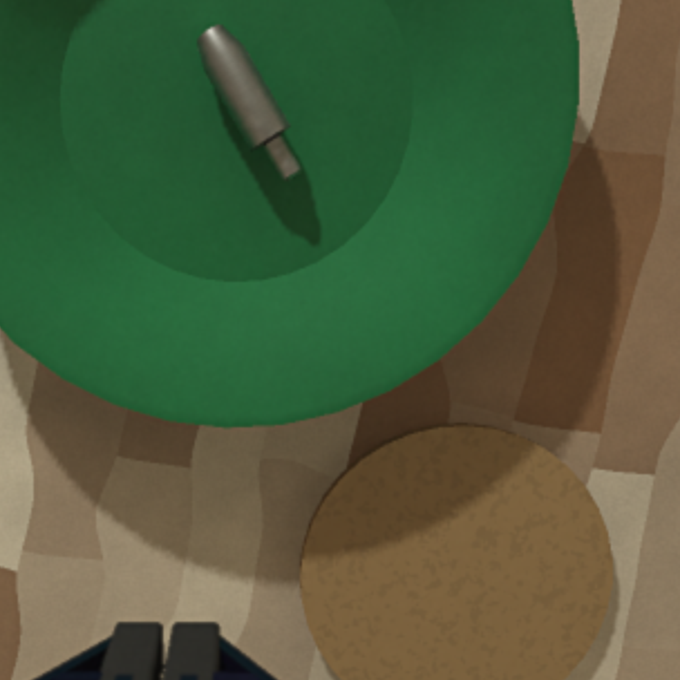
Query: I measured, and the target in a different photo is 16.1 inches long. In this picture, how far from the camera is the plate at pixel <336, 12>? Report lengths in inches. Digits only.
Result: 8.6
